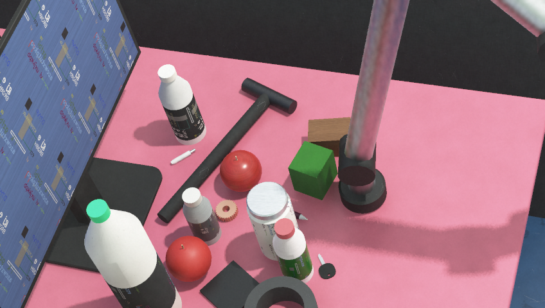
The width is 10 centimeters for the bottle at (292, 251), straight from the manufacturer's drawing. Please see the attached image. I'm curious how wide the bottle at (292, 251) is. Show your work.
Real span: about 10.0 cm (from the question)
So the width is 10.0 cm.
